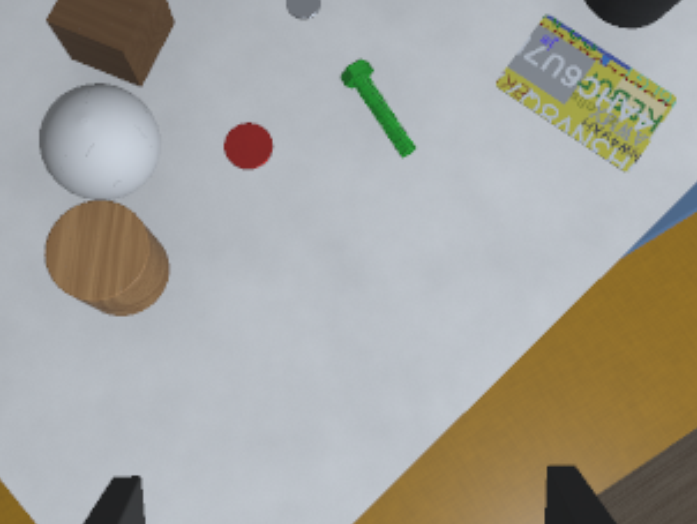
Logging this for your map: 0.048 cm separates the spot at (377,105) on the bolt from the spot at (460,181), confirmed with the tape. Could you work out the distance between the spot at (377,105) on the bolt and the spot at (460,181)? That 0.048 cm doesn't fit this picture. I'd estimate 5.9 cm.
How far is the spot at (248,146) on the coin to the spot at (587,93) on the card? Around 18.6 cm.
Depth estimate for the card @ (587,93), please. Around 42.7 cm.
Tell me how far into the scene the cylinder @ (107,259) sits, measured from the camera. Around 34.8 cm.
